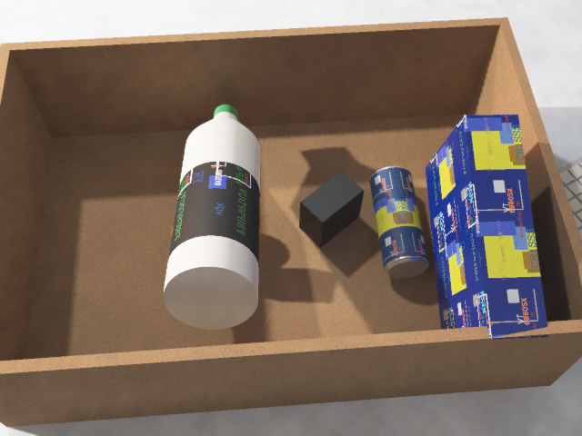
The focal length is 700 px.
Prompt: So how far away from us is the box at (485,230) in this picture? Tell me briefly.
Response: The depth is 0.656 m.

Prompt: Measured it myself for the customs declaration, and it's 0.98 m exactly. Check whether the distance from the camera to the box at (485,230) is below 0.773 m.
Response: nope

